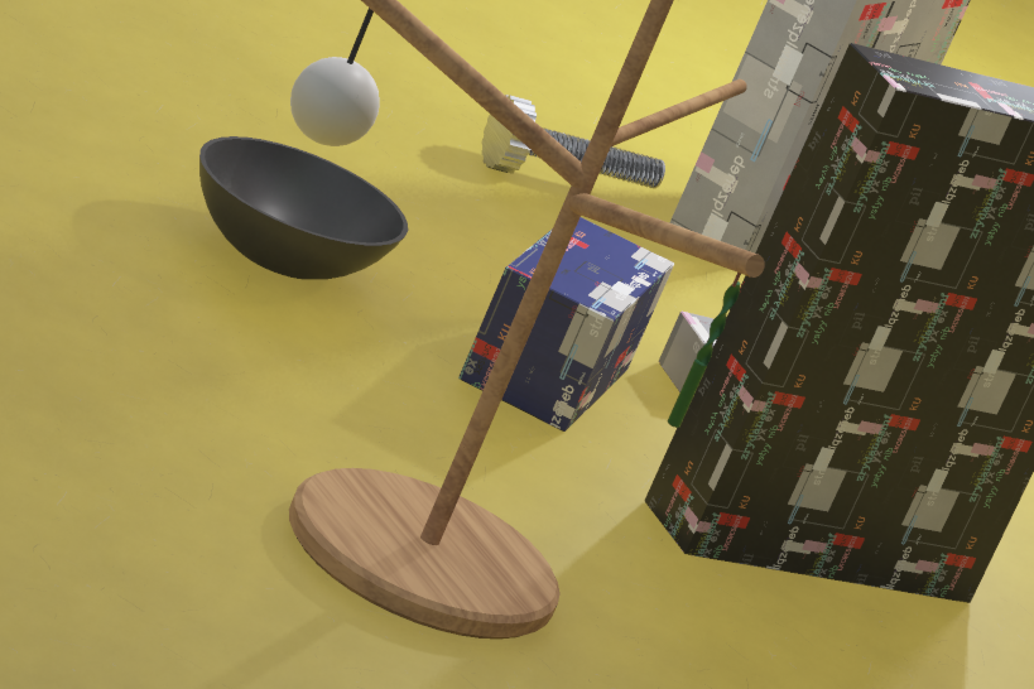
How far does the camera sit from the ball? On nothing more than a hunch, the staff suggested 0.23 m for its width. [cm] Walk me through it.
Physical size ≈ 4.2 cm
Edge pixels: (291, 101), (379, 101)
Apparent size = 379 - 291 = 88 px
Focal length ≈ 4330 px
Depth = focal length · physical size / apparent size = 4330 · 4.2 / 88 = 206.7 cm
